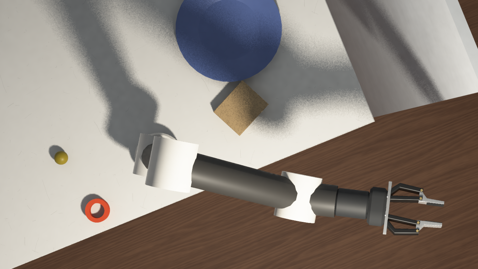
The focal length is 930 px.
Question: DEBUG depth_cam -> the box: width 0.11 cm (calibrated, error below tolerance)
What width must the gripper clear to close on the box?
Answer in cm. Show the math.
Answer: 0.11 cm can't be right, so I'll go by the picture.
Distance ≈ 198.1 cm
Edges: (226, 123), (255, 92)
Size in pixels = sqrt((255 - 226)^2 + (123 - 92)^2) = 42 px
Actual size = distance * size in pixels / focal length = 198.1 * 42 / 930 = 8.9 cm
